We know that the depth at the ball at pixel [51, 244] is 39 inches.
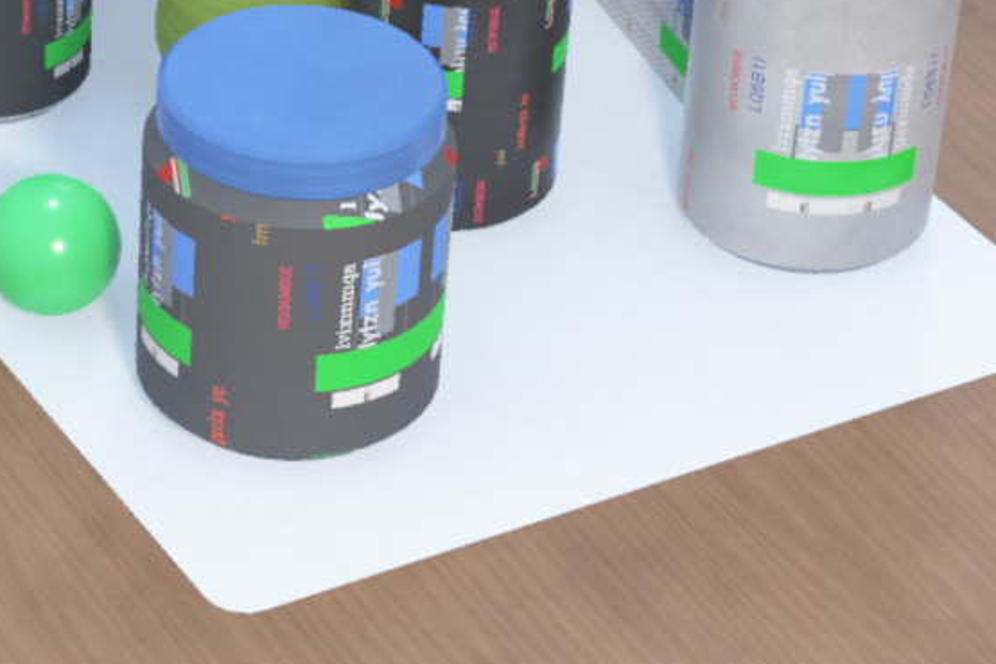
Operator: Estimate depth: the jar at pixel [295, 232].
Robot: approximately 37 inches
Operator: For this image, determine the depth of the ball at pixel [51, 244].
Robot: 39 inches
